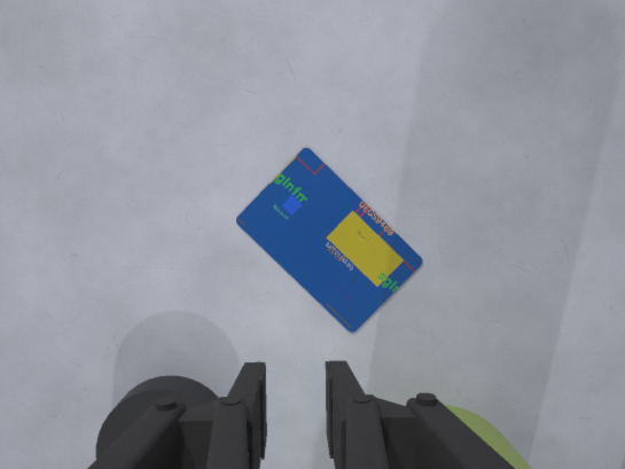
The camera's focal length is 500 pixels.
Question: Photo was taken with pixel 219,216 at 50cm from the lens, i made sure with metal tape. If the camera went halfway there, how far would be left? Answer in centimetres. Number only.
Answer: 25

